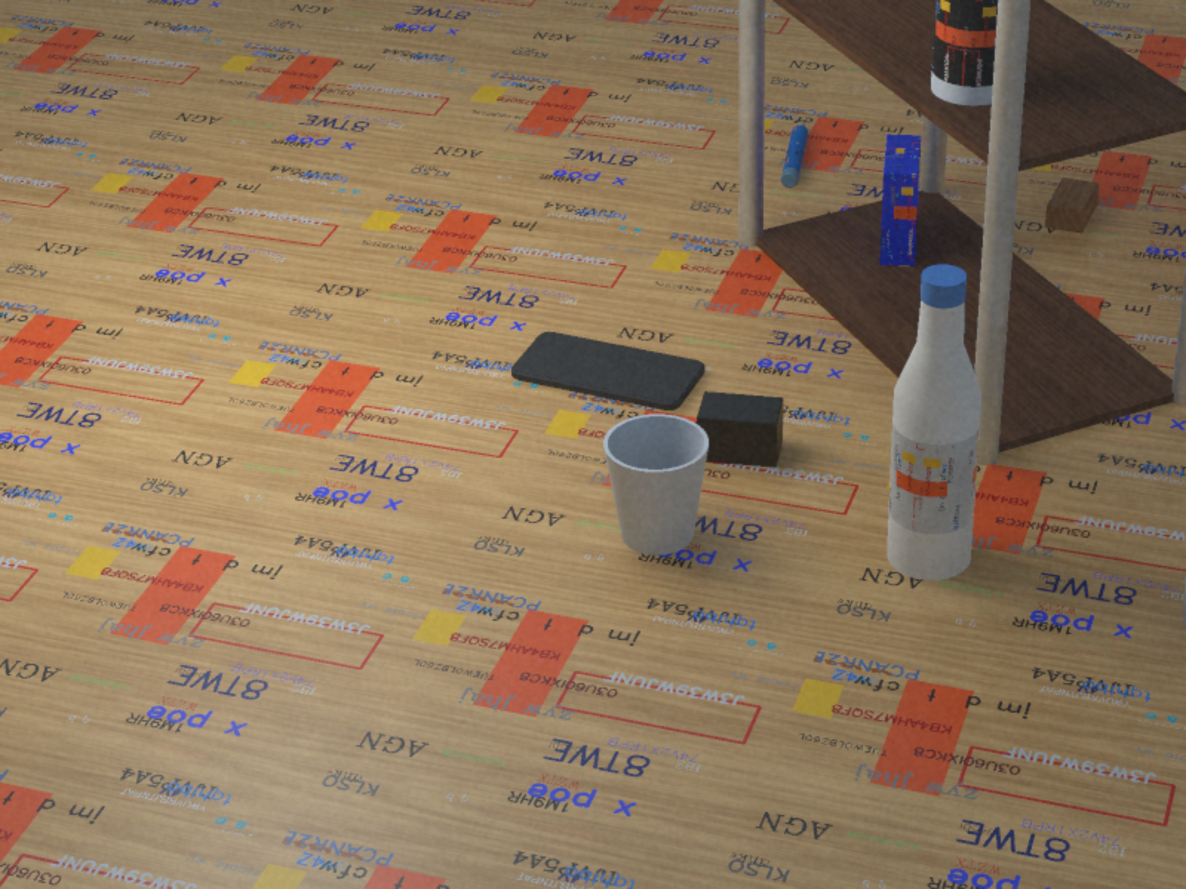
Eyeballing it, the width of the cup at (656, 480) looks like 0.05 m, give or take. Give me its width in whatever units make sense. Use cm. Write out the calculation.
Distance from the camera ≈ 178.4 cm
Edges: (611, 484), (701, 484)
Size in pixels = 701 − 611 = 90 px
Focal length ≈ 2510 px
Actual size = distance from the camera × size in pixels / focal length = 178.4 × 90 / 2510 = 6.4 cm
